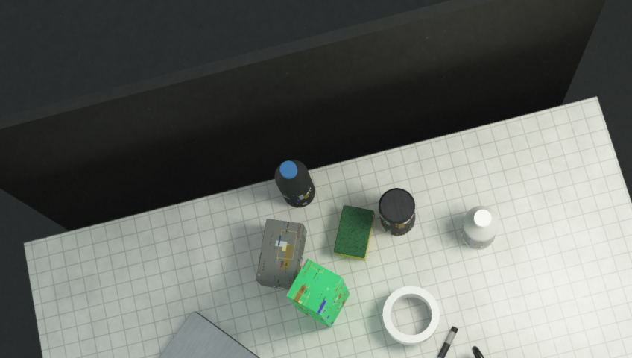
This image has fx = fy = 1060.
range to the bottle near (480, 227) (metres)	1.9
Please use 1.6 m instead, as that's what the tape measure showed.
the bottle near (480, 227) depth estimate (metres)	1.6
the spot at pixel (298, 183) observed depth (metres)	1.6
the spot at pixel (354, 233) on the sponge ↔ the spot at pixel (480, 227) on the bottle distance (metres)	0.2
